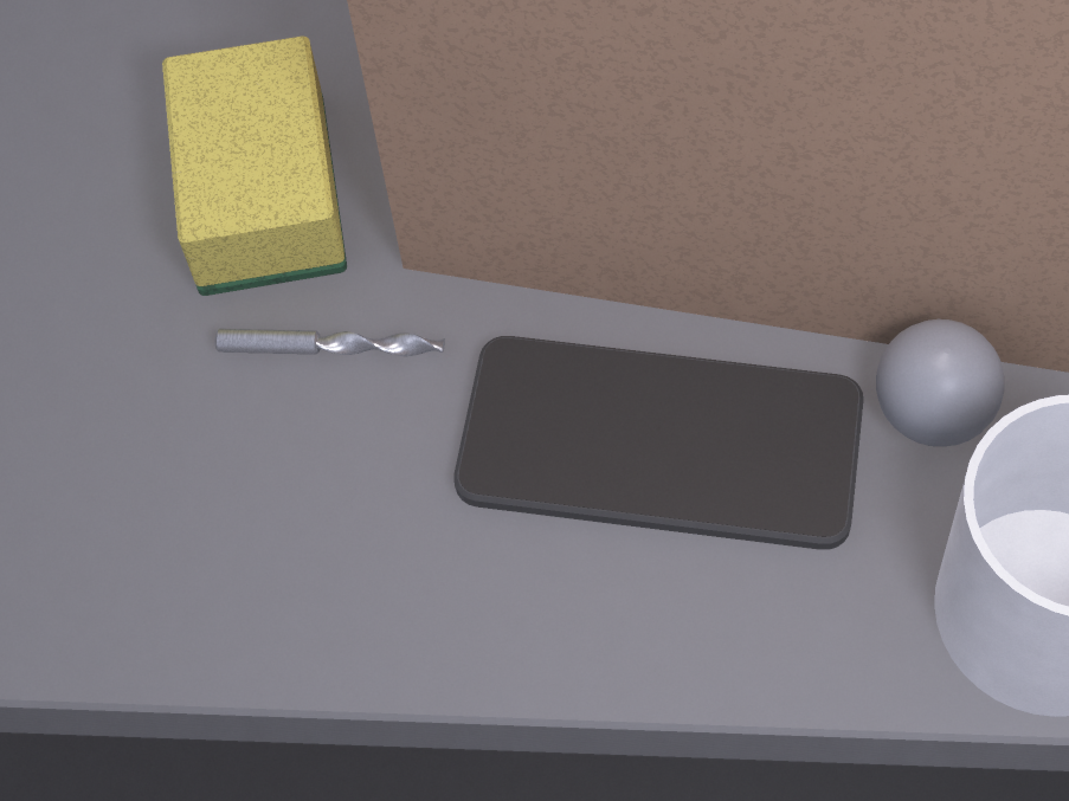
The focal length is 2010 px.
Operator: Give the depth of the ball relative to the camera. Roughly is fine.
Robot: The depth is 70 cm.
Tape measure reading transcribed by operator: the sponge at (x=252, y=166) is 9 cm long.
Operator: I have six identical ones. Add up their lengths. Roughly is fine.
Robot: That would be 54 cm.
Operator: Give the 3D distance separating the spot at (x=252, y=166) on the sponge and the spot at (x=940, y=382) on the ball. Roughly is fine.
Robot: It comes to 25 cm.
